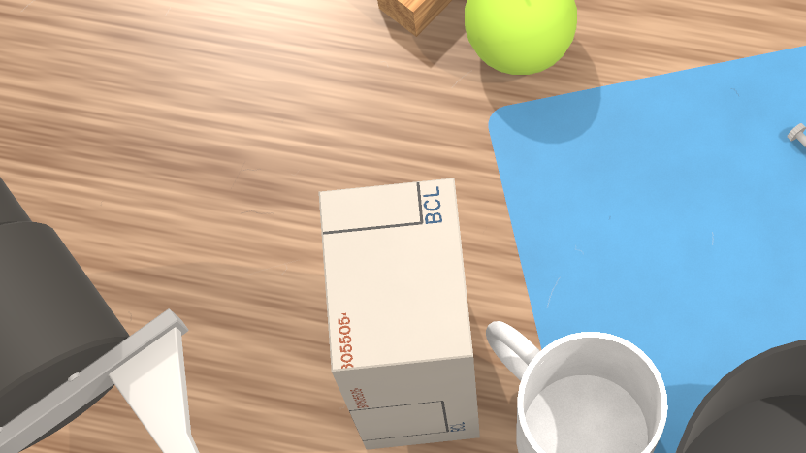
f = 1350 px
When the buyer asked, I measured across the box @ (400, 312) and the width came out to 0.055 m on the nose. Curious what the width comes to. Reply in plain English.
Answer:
0.055 m, as you mentioned.
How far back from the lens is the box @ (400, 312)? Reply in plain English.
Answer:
0.532 m.
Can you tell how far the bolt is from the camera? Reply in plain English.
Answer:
0.699 m.
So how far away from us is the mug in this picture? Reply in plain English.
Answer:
Depth: 0.658 m.
